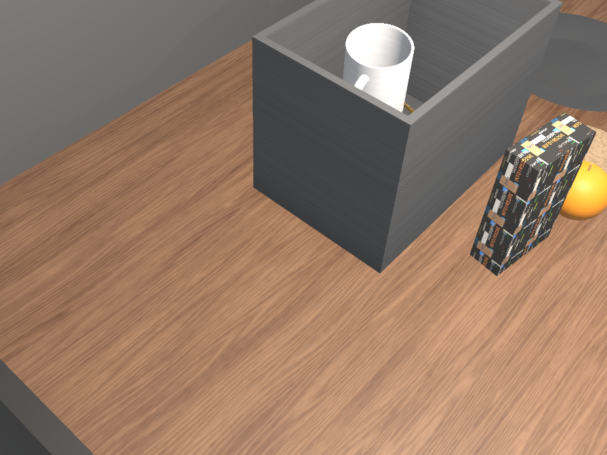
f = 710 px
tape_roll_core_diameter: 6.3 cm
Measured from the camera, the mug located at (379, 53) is 80 cm away.
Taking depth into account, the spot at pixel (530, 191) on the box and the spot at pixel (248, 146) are 39 cm apart.
